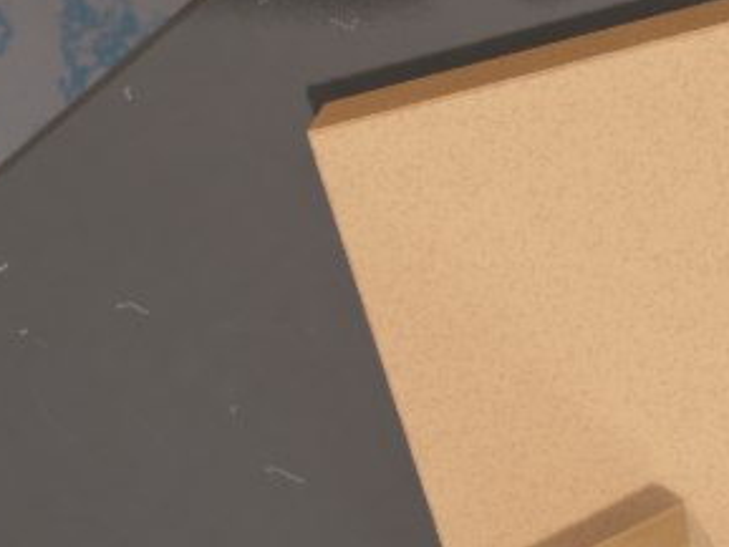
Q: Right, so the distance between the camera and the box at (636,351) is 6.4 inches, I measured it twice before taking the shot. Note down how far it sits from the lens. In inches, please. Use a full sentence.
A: The camera sees the box at (636,351) at a depth of 6.4 inches.
